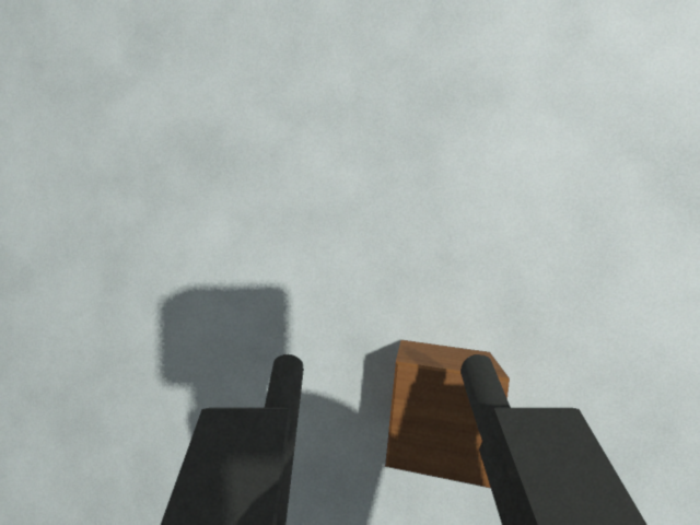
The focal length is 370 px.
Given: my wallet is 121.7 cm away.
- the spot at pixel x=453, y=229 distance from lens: 15 cm.
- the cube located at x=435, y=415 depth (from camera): 11.7 cm.
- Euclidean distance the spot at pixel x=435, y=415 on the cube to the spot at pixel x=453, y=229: 7.1 cm.
